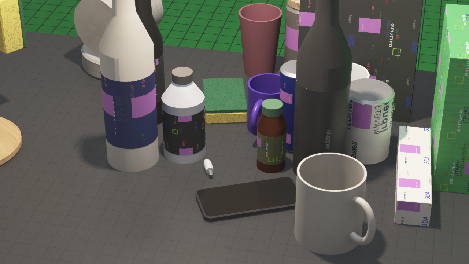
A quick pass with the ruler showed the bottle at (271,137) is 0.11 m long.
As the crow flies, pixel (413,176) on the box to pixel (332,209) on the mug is 0.17 m.
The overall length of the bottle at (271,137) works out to 0.11 m.
